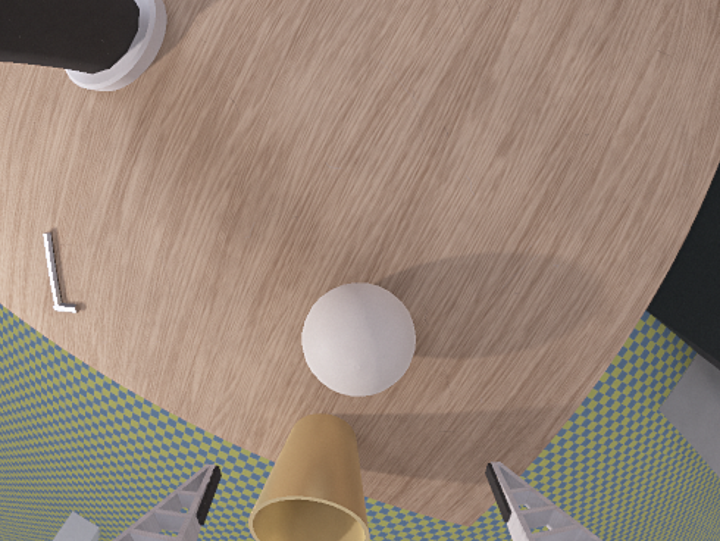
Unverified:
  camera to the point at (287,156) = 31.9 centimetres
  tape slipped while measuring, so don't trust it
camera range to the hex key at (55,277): 27.7 centimetres
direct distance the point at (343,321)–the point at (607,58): 26.9 centimetres
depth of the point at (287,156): 25.5 centimetres
